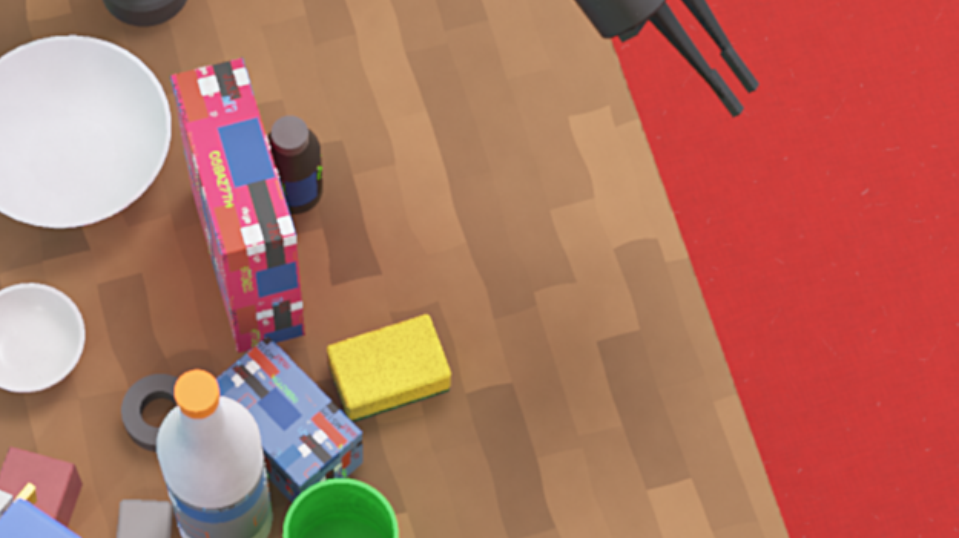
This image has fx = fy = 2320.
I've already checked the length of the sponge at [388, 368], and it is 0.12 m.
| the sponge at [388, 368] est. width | 0.08 m |
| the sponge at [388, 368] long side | 0.12 m |
